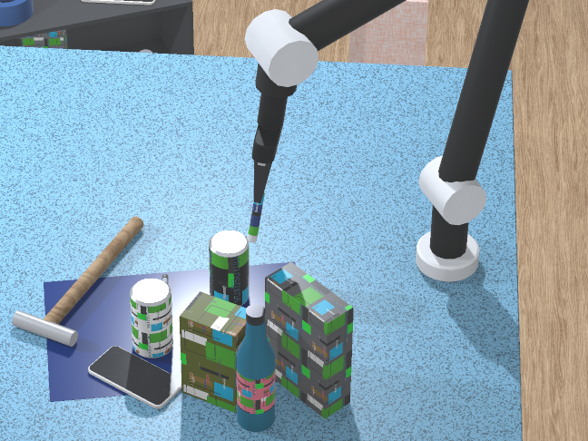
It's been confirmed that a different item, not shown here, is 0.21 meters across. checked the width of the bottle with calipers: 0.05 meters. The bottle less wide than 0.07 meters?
Yep.
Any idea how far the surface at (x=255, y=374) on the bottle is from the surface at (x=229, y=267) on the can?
0.25 meters.
